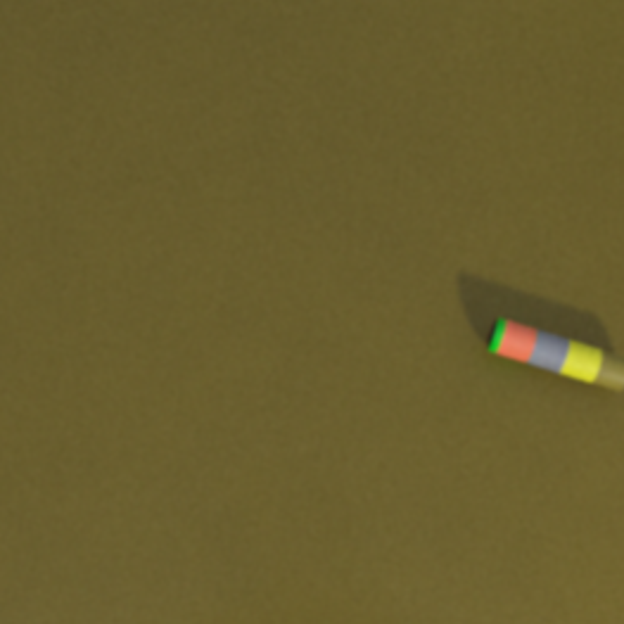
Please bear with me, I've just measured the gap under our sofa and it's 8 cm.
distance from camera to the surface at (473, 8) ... 33 cm
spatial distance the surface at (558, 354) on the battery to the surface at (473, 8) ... 13 cm
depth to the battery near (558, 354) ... 28 cm
